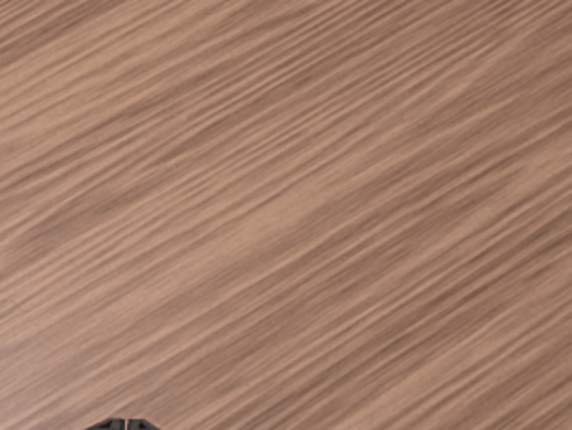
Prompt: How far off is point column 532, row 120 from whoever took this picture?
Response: 31.2 centimetres

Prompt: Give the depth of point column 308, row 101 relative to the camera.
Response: 30.7 centimetres

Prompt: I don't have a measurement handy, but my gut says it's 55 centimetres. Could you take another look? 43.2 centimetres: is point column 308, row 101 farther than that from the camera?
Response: Nope

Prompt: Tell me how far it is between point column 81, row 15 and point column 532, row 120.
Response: 26.2 centimetres

